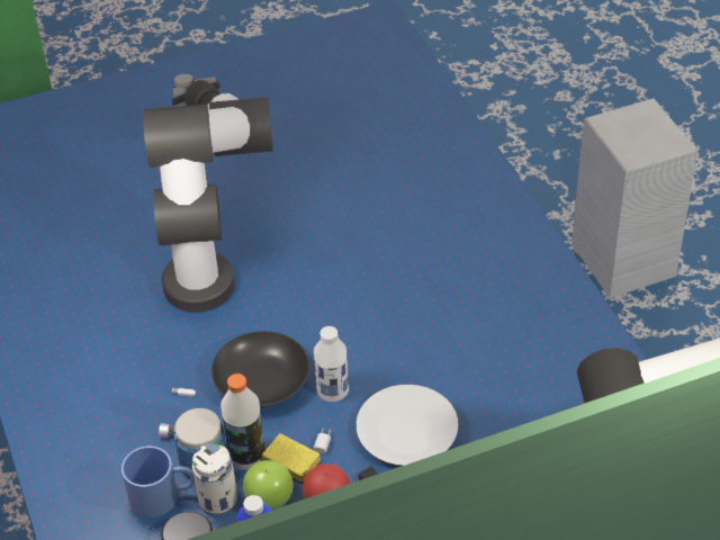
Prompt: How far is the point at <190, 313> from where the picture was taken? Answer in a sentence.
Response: Its depth is about 9.4 feet.

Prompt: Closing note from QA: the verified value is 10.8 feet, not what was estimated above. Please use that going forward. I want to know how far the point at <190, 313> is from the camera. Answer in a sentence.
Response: That's 10.8 feet.

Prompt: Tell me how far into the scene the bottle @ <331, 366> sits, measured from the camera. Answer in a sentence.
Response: The camera is 9.9 feet from the bottle @ <331, 366>.

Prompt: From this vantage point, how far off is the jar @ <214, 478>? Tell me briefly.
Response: Depth: 9.3 feet.

